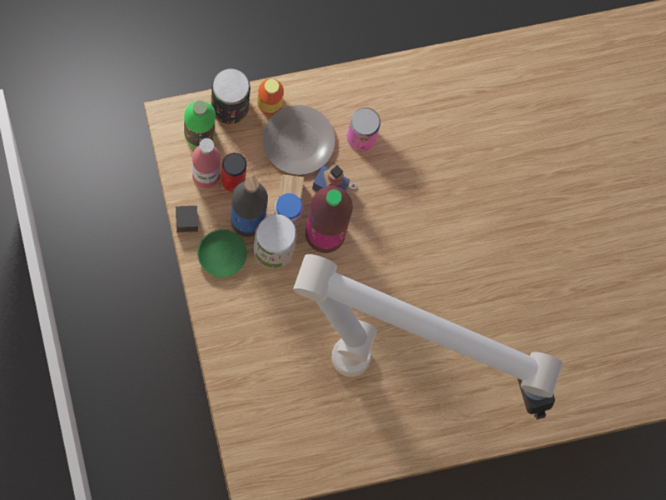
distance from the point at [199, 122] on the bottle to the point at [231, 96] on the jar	0.09 metres.
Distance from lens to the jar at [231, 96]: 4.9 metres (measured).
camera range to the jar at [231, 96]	4.9 metres.
